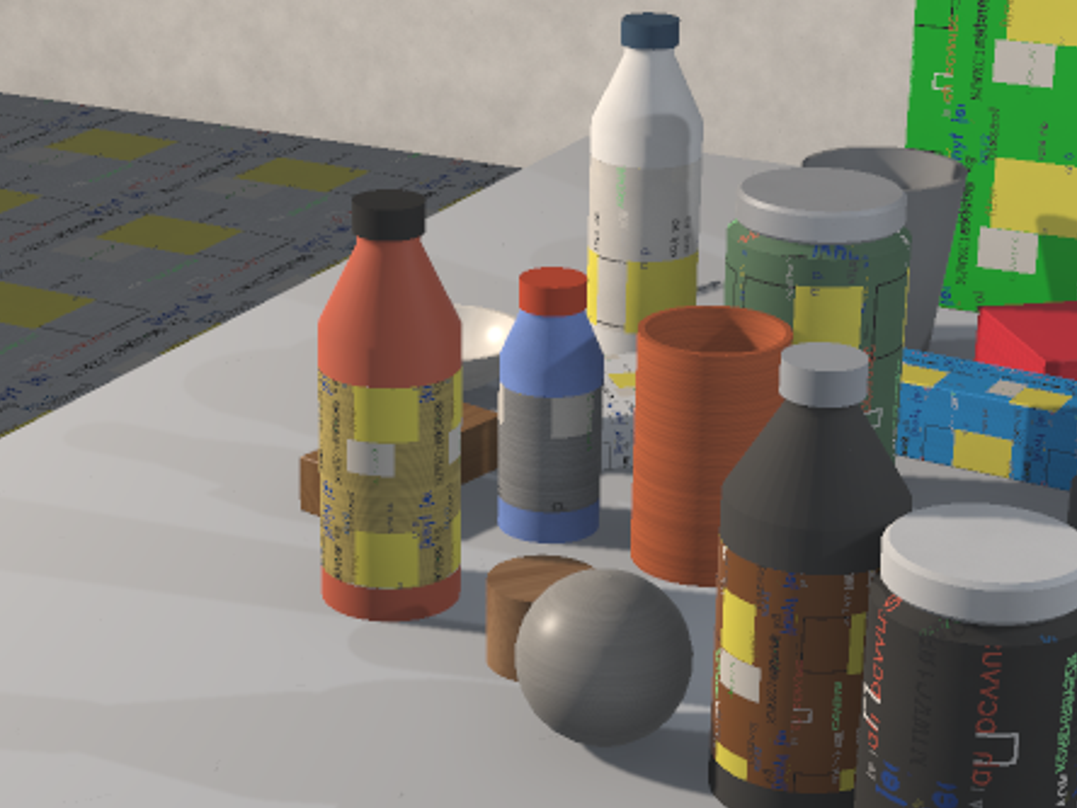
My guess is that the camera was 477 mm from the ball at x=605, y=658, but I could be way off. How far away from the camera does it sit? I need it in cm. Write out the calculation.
Real span ≈ 6.4 cm
Opposite edges: (542, 720), (666, 596)
Apparent span = √((666 − 542)² + (720 − 596)²) = 175 px
Focal length ≈ 2590 px
Depth = focal length × real span ÷ apparent span = 2590 × 6.4 ÷ 175 = 94.7 cm
